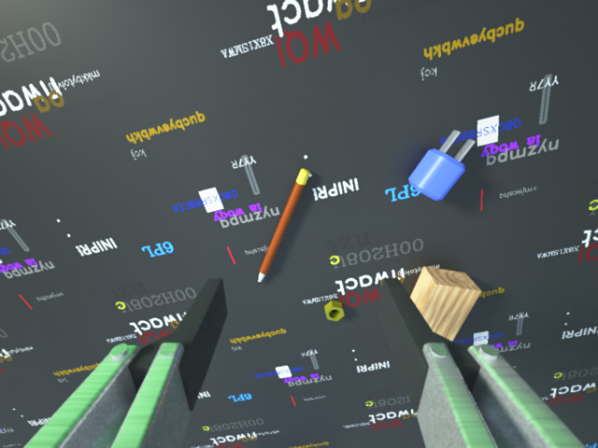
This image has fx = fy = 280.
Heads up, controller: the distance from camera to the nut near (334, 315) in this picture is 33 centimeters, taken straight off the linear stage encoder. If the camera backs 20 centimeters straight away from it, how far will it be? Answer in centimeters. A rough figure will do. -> 53 centimeters
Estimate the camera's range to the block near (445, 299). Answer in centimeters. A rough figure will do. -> 29 centimeters
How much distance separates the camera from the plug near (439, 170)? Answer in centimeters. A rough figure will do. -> 23 centimeters
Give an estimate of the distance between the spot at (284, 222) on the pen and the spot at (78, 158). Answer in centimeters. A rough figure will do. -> 20 centimeters
